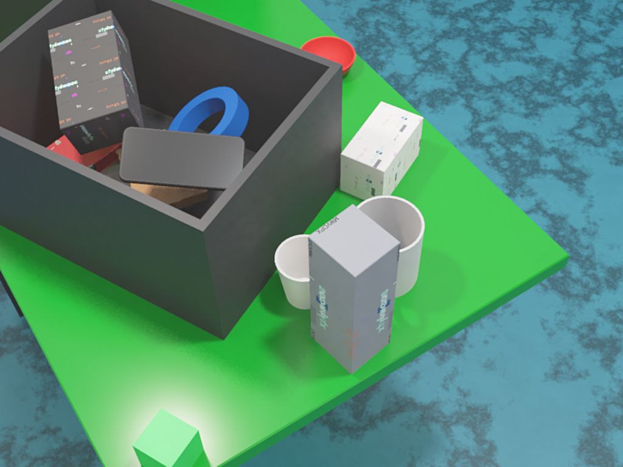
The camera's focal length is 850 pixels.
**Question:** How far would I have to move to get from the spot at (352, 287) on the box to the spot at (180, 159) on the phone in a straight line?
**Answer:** approx 27.8 cm

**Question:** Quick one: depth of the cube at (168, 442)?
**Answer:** Depth: 92.2 cm.

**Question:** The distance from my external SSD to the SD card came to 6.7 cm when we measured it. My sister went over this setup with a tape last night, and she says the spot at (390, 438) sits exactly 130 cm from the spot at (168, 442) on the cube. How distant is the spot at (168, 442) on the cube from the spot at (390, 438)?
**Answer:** It comes to 130 cm.

